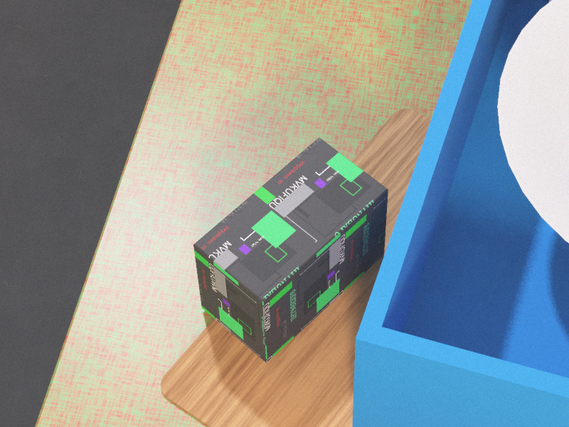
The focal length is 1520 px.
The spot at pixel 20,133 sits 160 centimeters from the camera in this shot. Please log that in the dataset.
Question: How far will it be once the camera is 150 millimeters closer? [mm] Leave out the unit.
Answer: 1450

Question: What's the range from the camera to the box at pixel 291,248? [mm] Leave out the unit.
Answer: 779

